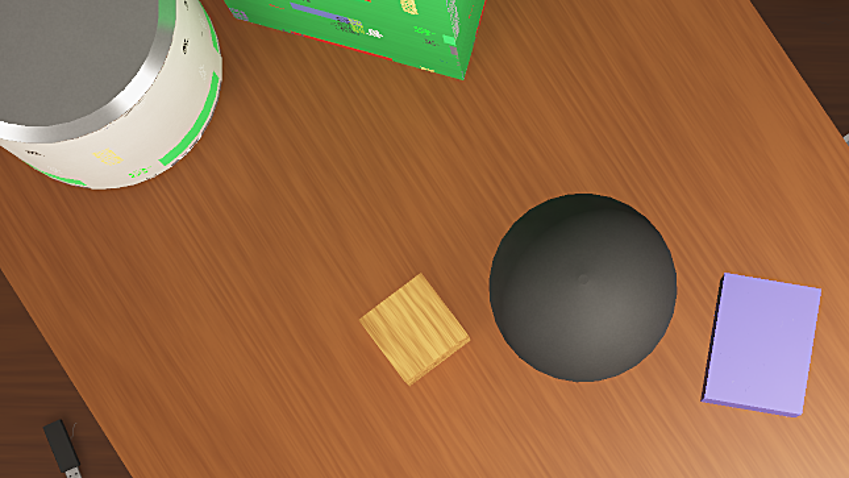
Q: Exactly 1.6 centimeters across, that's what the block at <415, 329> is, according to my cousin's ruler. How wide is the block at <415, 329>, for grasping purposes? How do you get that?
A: Real span = 1.6 cm (as stated)
So the width is 1.6 cm.
